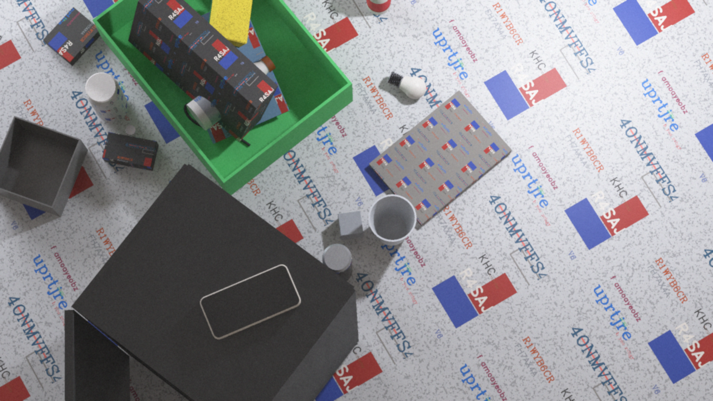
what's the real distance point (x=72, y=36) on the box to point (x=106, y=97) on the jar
21 cm.
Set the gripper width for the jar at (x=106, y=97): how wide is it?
6 cm.
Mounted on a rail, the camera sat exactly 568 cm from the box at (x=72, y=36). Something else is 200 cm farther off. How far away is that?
768 cm.
